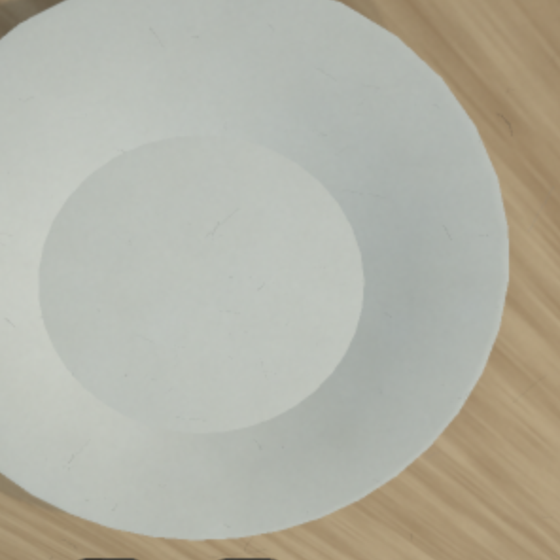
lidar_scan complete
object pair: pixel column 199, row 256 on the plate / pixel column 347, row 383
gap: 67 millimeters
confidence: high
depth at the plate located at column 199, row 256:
186 millimeters
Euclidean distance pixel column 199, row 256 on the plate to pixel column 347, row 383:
67 millimeters
